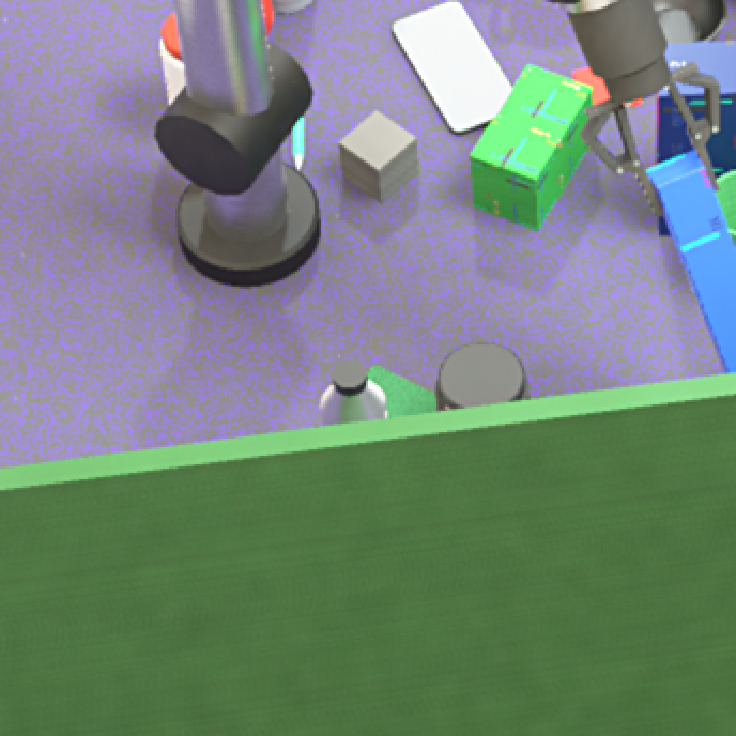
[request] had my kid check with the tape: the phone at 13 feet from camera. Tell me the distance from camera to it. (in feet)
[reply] 13 feet
